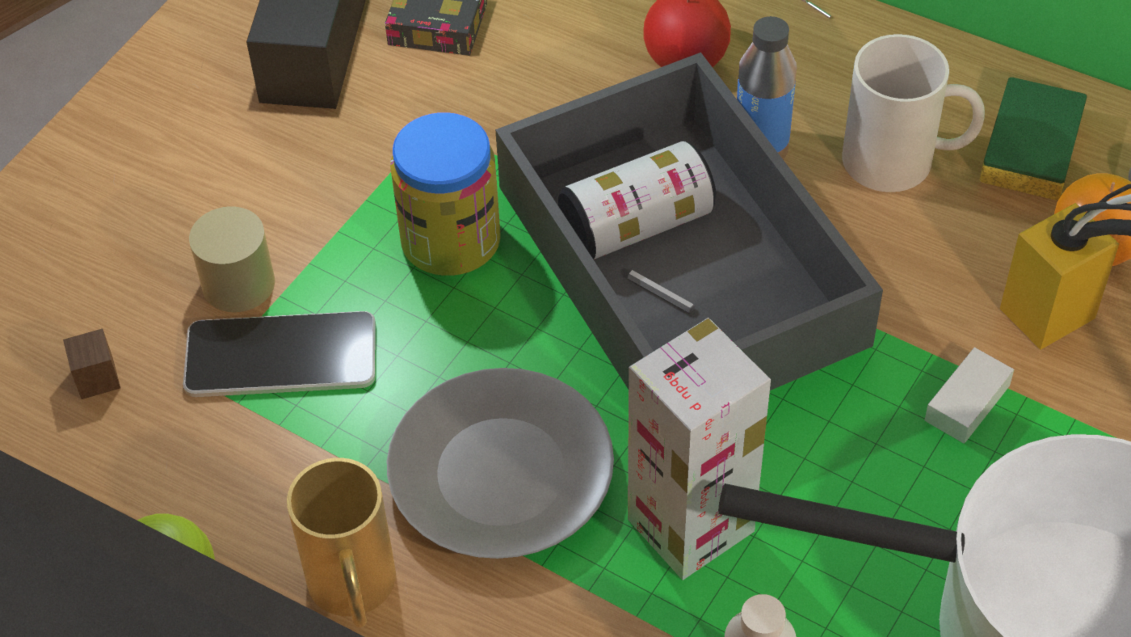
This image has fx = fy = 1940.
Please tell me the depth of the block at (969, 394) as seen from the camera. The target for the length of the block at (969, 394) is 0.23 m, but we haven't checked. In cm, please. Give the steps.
True size: about 7.6 cm
Endpoints: (941, 430), (996, 359)
Size in the image = sqrt((996 - 941)^2 + (430 - 359)^2) = 90 px
Depth = focal length * true size / size in the image = 1940 * 7.6 / 90 = 163.8 cm
